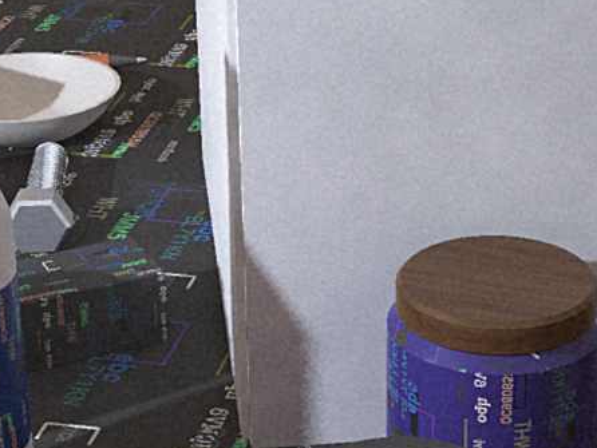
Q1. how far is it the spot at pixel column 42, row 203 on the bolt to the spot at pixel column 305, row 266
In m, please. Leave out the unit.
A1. 0.249

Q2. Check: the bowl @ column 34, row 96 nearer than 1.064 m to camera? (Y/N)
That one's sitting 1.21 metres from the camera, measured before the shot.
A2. N

